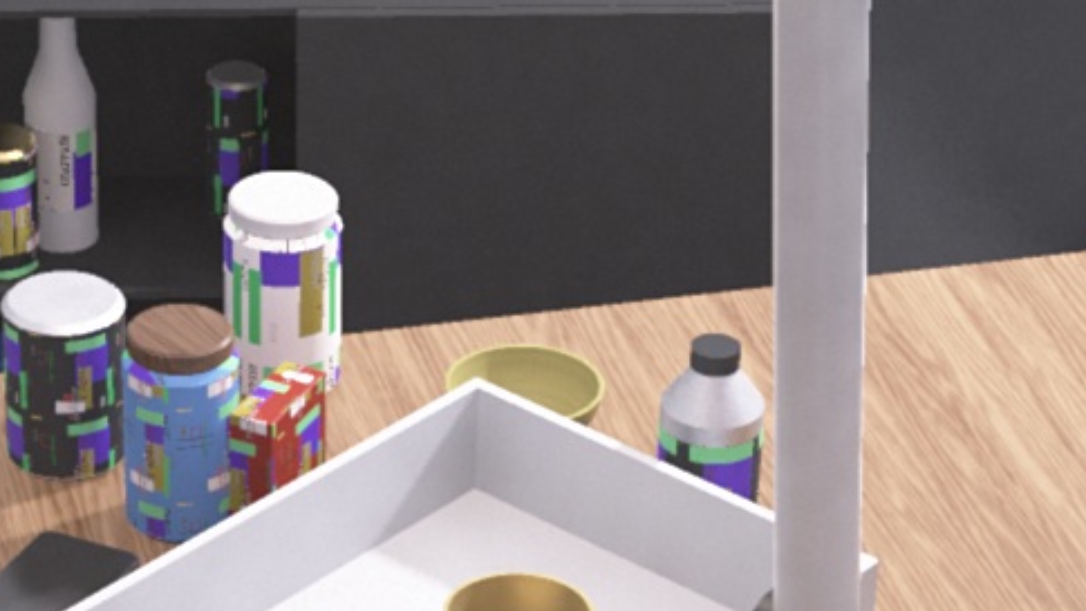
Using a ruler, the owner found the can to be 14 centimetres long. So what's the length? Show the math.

Actual span: about 14.0 cm, as given
So the length is 14.0 cm.
